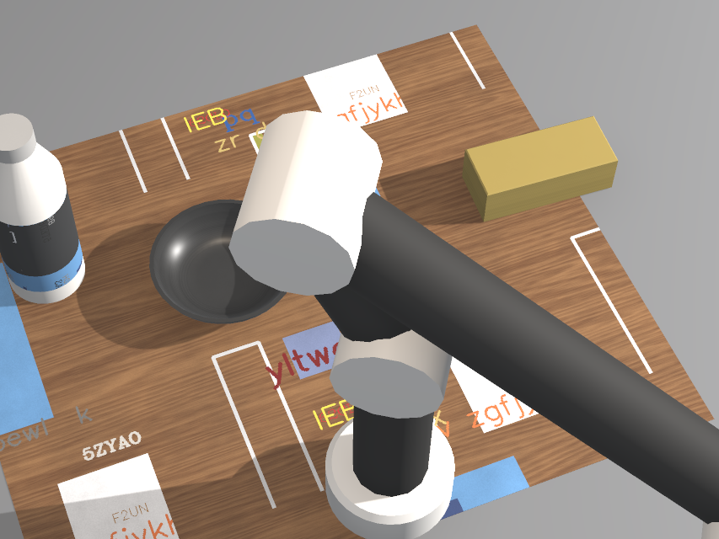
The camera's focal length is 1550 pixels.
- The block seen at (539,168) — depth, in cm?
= 110.3
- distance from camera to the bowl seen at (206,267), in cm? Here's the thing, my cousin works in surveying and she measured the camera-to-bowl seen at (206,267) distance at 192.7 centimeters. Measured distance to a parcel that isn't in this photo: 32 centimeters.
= 192.7
